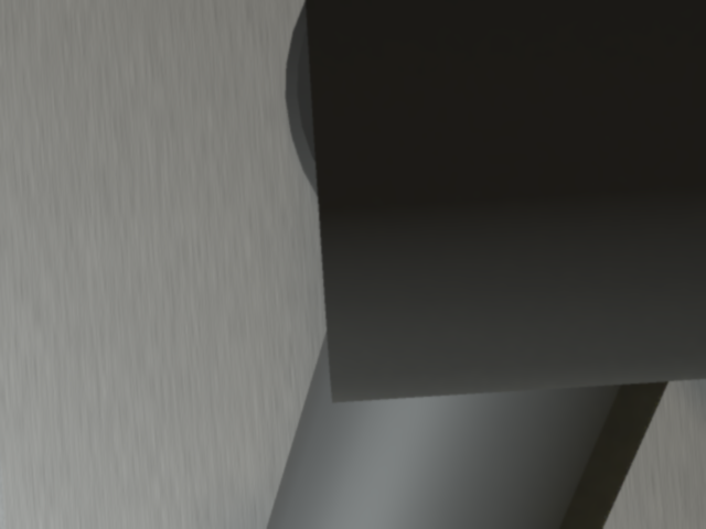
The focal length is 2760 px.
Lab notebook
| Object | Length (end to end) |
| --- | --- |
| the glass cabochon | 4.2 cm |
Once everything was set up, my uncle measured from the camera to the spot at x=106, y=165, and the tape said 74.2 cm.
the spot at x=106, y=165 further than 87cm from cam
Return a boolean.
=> False
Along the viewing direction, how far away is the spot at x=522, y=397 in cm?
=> The camera is 44.5cm from the spot at x=522, y=397.
